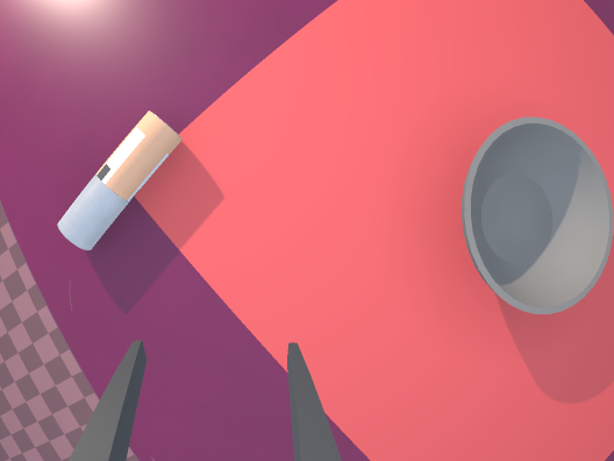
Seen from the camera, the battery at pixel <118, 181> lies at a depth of 6.6 inches.
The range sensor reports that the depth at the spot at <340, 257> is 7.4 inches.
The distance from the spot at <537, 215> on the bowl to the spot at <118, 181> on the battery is 8 inches.
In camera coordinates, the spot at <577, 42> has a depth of 7.9 inches.
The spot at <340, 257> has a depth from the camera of 7.4 inches.
